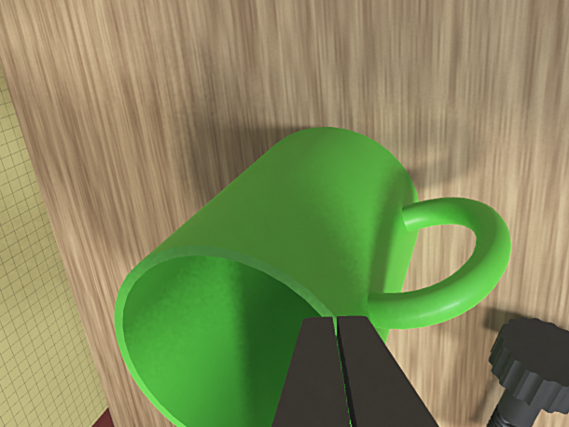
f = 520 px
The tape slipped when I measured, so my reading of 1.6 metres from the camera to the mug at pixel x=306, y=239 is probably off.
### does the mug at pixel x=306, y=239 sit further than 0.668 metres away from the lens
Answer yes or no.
No

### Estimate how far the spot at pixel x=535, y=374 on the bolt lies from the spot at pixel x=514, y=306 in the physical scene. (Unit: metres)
The direct distance between the spot at pixel x=535, y=374 on the bolt and the spot at pixel x=514, y=306 works out to 0.037 metres.

